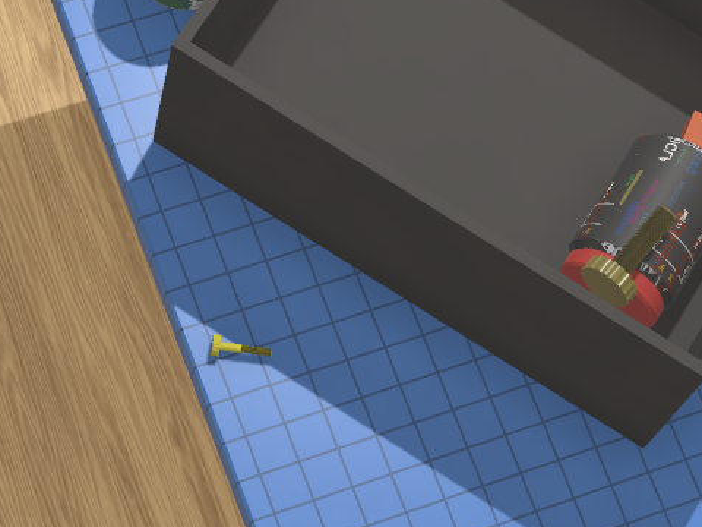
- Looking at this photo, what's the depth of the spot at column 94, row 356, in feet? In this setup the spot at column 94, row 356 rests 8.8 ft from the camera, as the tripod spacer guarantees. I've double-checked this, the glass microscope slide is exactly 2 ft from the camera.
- 8.8 ft
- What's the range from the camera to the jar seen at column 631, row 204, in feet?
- 6.4 ft
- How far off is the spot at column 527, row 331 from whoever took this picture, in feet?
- 6.2 ft
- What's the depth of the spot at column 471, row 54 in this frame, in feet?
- 6.7 ft
